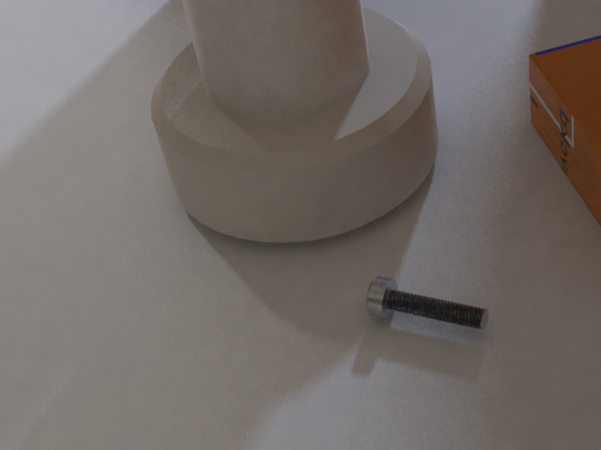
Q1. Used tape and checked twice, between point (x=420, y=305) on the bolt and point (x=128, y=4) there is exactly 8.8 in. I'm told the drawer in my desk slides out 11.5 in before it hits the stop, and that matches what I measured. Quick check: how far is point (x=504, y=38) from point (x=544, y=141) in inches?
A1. 2.5 in

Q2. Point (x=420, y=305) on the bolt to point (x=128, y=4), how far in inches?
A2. It's 8.8 in.

